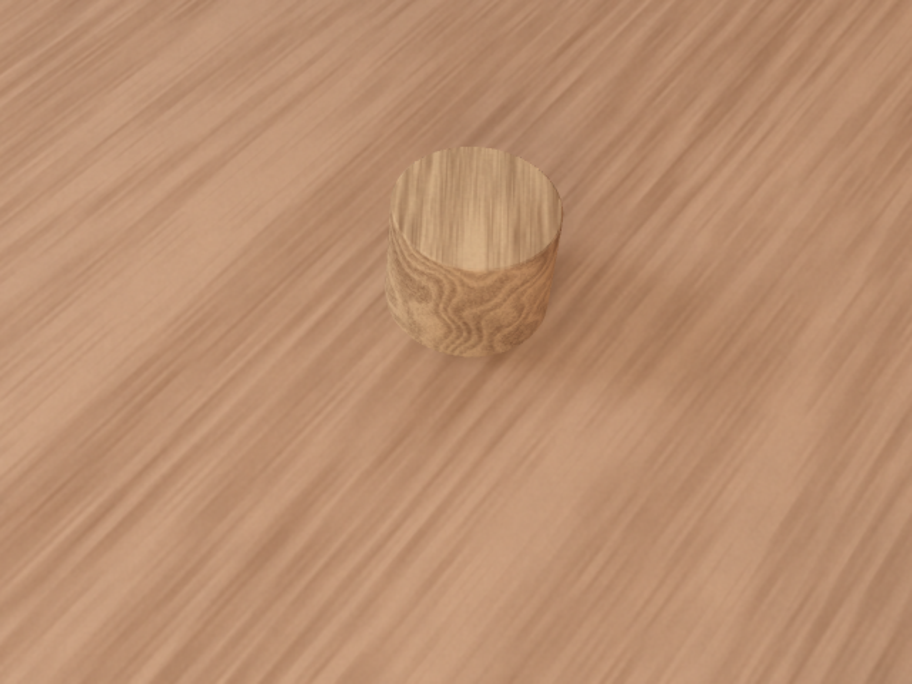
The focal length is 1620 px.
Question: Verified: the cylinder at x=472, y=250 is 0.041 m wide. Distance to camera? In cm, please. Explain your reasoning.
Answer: Real size ≈ 4.1 cm (your figure)
Endpoints: (388, 246), (555, 256)
Size in the image = √((555 − 388)² + (256 − 246)²) = 167 px
Depth = focal length × real size / size in the image = 1620 × 4.1 / 167 = 39.8 cm
